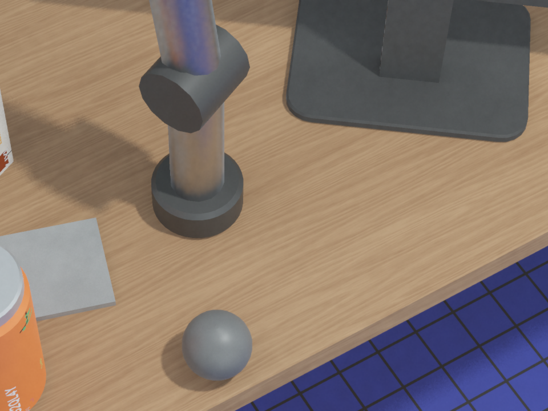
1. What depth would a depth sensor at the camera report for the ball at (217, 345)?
122 cm.
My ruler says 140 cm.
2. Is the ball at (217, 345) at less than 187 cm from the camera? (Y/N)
Y.
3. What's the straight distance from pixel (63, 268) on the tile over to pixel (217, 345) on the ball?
20 cm.
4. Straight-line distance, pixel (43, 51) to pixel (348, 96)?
33 cm.
